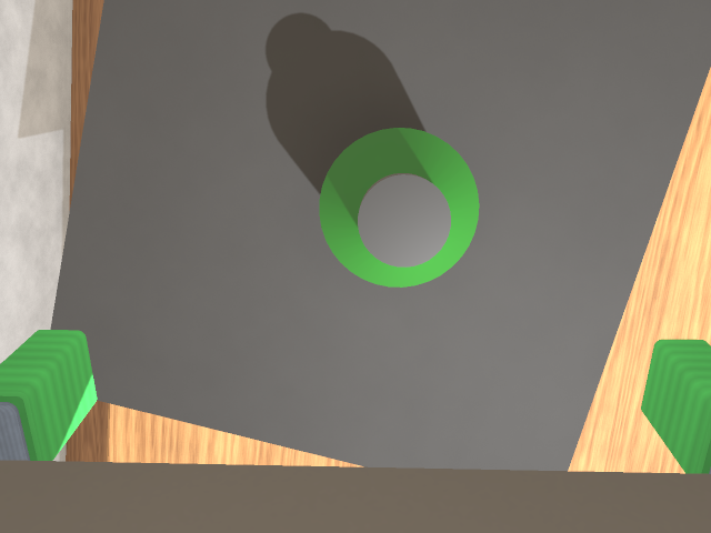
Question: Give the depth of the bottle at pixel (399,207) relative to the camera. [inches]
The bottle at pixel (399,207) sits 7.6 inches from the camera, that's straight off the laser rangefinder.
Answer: 7.6

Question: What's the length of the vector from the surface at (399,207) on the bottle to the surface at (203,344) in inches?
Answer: 7.5

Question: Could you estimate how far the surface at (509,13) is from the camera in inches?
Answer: 12

